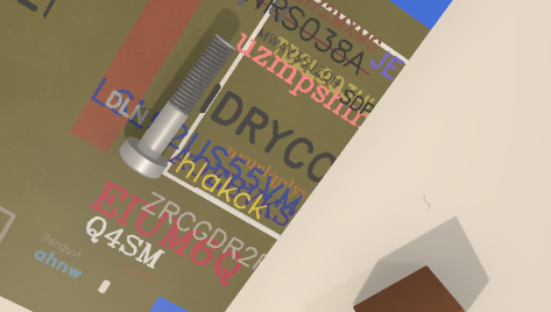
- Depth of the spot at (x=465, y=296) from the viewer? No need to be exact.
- Approx. 28 cm
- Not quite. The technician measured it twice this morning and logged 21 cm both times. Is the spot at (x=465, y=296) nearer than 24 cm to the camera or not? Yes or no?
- Yes
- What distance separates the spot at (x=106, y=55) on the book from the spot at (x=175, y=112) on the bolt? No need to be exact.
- Approx. 2 cm
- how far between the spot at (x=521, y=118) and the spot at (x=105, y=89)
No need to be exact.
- Approx. 12 cm
